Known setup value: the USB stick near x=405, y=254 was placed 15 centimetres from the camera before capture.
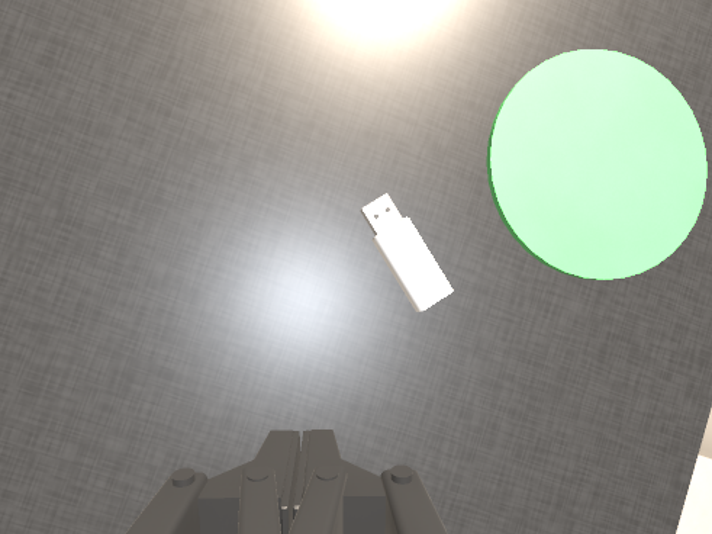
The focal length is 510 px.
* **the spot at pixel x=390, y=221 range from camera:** 15 centimetres
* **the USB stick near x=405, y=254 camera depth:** 15 centimetres
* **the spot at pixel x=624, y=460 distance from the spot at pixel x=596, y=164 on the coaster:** 9 centimetres
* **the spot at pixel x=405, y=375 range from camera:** 16 centimetres
